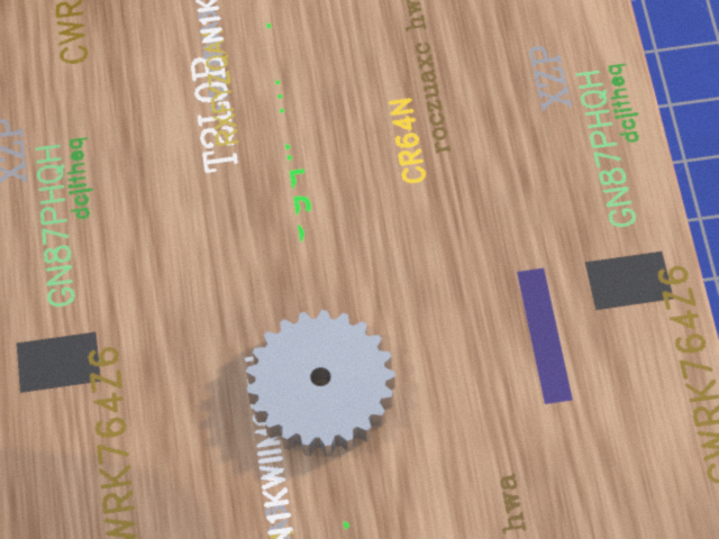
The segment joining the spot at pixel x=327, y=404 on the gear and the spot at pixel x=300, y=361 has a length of 2 cm.
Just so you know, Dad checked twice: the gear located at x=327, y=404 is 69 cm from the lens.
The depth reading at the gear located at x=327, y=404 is 69 cm.
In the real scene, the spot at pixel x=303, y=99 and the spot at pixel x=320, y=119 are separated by 1 cm, point to point.
